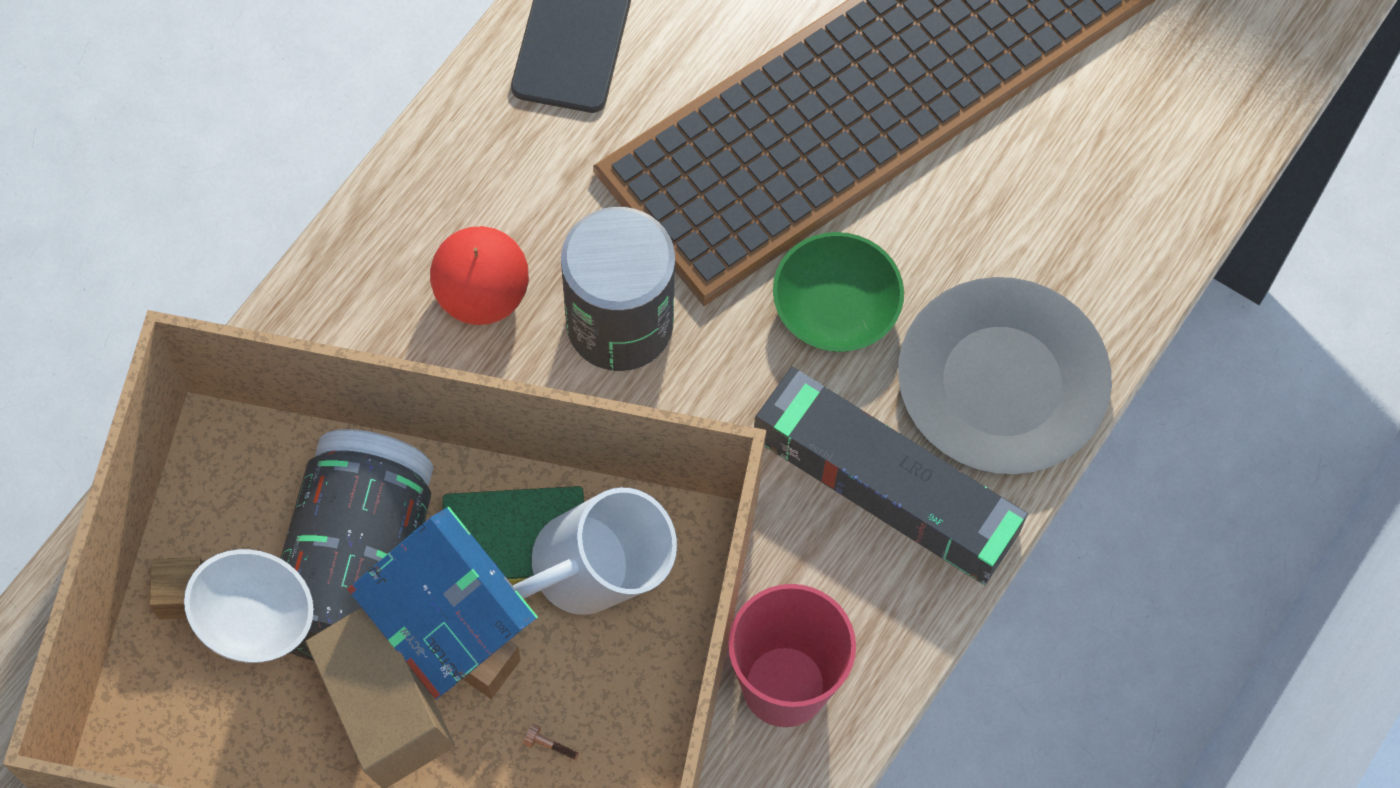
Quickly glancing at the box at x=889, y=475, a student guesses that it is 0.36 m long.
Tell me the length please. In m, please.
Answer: ~0.19 m
